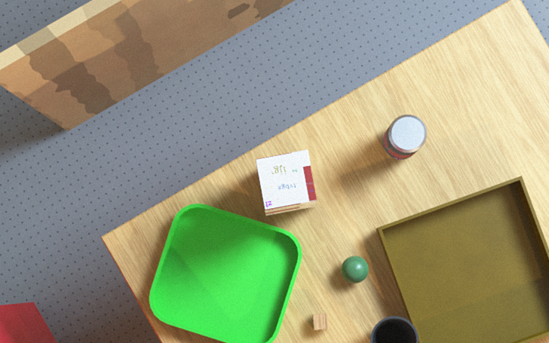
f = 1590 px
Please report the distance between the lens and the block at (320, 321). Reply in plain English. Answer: Roughly 2.27 meters from the viewpoint.
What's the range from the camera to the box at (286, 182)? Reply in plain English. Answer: Somewhere near 2.12 meters.
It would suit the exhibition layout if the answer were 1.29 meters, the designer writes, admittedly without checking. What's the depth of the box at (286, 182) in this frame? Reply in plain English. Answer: Close to 2.12 meters.
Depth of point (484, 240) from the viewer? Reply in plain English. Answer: The depth is 2.3 meters.
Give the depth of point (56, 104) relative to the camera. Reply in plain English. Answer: 2.65 meters or so.
